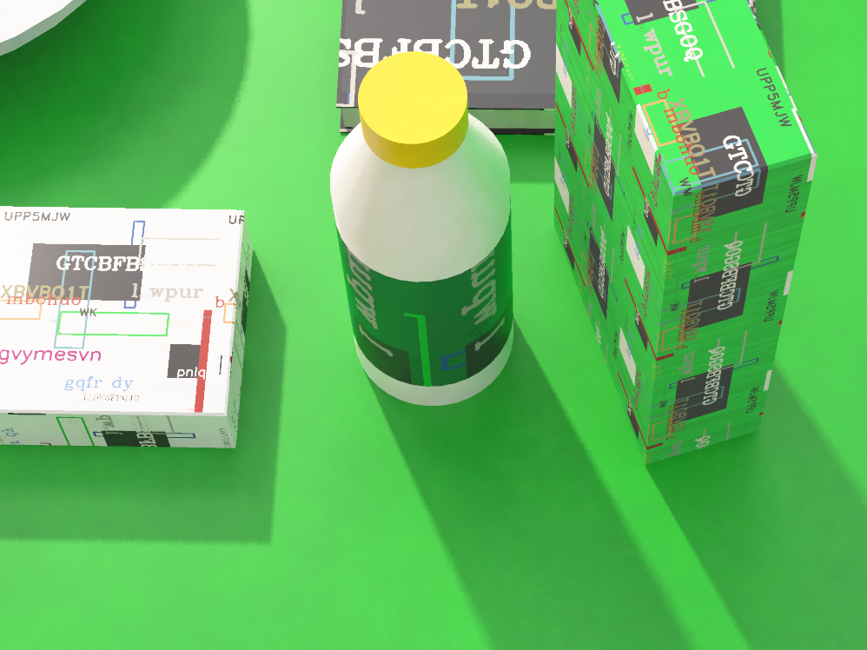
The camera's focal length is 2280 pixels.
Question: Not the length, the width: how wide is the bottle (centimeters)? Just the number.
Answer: 5.1

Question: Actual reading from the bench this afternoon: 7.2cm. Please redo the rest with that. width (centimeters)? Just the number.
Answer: 7.2

